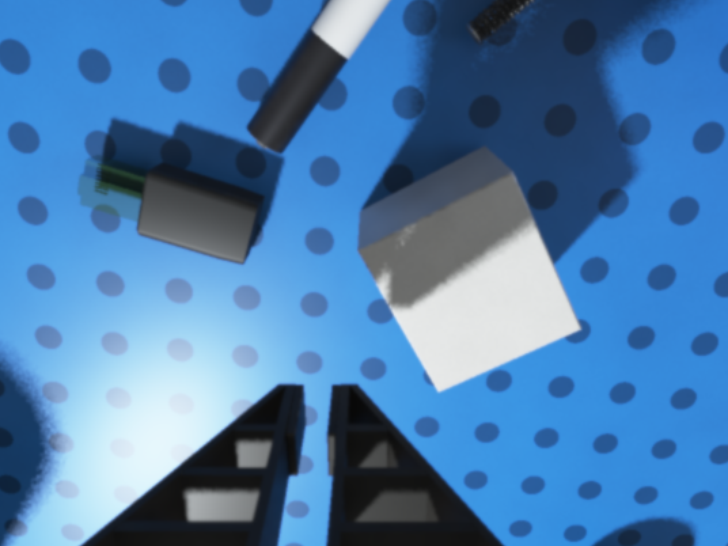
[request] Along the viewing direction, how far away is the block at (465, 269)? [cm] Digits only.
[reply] 12.4
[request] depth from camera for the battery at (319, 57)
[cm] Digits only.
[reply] 12.9
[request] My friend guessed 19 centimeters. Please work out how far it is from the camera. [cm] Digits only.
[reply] 12.9
